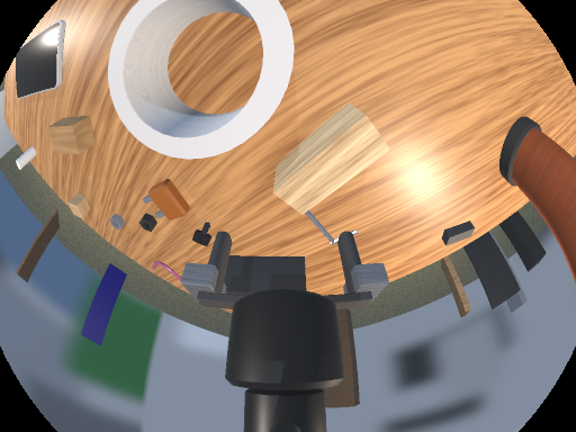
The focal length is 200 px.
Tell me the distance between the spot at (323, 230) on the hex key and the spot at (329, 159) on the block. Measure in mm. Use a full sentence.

The direct distance between the spot at (323, 230) on the hex key and the spot at (329, 159) on the block works out to 100 mm.

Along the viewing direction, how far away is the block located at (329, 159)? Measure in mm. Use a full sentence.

The scene depth at the block located at (329, 159) is 109 mm.

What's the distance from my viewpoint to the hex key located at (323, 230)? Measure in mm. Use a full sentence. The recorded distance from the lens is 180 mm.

The depth of the hex key located at (323, 230) is 180 mm.

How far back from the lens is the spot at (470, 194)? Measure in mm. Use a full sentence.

The scene depth at the spot at (470, 194) is 149 mm.

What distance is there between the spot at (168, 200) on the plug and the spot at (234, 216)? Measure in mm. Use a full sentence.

The straight-line distance between the spot at (168, 200) on the plug and the spot at (234, 216) is 62 mm.

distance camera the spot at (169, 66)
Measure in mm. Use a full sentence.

The range from the camera to the spot at (169, 66) is 85 mm.

